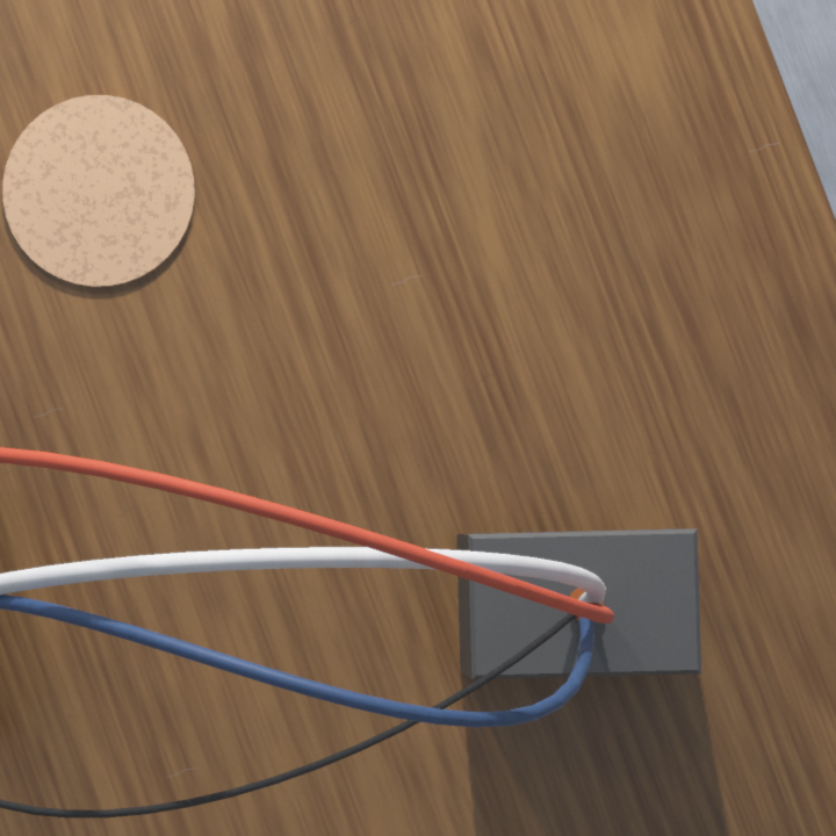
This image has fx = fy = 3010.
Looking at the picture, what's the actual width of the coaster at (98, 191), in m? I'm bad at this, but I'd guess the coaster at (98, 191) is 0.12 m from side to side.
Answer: About 0.09 m
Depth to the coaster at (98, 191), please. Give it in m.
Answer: About 1.46 m
